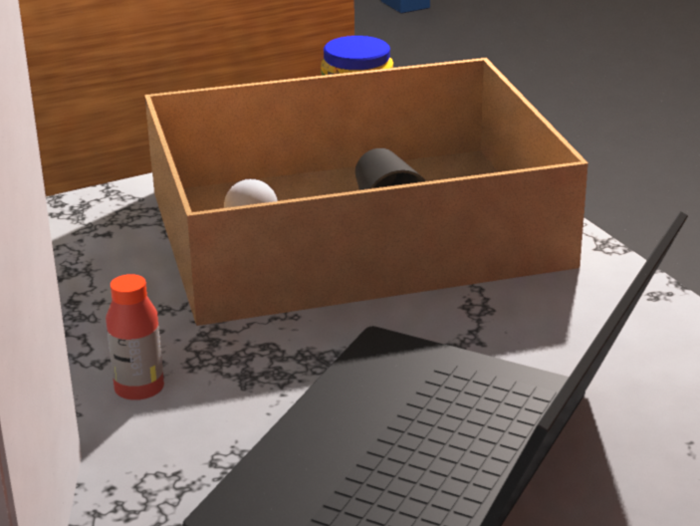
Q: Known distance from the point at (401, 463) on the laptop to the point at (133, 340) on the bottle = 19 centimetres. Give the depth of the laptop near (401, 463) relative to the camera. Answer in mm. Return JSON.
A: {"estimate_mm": 823}
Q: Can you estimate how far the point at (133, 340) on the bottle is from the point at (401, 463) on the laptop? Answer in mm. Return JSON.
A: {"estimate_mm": 190}
